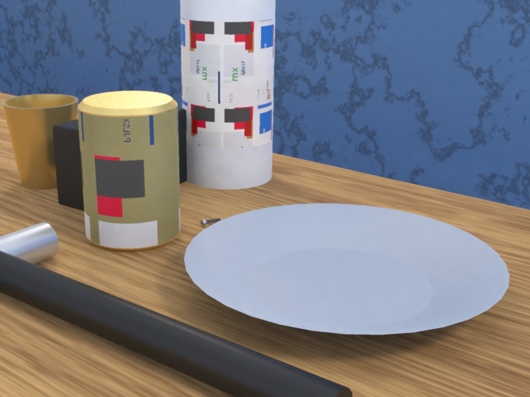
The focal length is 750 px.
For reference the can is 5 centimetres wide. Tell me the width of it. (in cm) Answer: 5 centimeters
